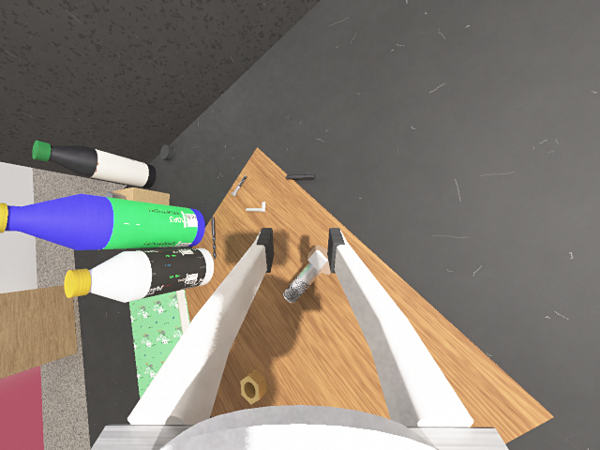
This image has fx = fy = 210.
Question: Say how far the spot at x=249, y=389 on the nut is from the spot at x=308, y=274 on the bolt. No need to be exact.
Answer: About 20 centimetres

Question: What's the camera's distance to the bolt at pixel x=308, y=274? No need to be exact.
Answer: About 25 centimetres

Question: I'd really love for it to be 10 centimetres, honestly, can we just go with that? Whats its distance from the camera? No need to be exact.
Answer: About 25 centimetres

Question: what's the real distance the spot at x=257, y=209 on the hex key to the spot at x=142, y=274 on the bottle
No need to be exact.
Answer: About 17 centimetres

